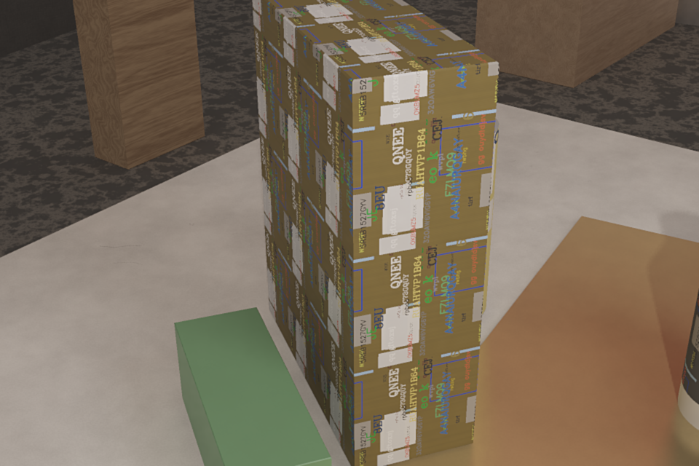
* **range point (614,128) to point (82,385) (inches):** 99.9
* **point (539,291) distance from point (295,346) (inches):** 7
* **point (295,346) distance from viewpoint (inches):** 22.5
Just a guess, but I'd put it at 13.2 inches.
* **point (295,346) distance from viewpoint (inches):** 22.5
